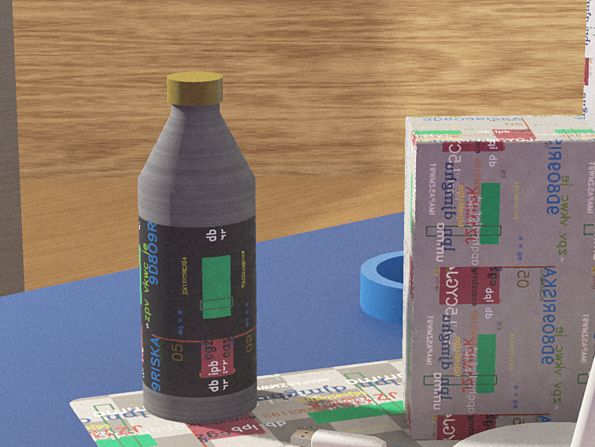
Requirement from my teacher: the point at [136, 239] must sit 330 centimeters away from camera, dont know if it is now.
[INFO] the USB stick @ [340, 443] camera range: 98.1 centimeters.
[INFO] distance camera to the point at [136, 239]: 397.3 centimeters.
